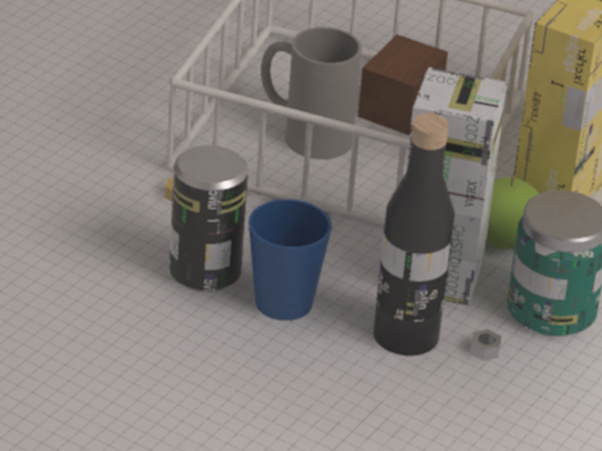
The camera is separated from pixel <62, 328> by 7.6 feet.
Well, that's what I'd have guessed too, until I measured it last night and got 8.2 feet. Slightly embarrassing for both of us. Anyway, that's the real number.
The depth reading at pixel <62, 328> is 8.2 feet.
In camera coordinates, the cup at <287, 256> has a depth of 8.1 feet.
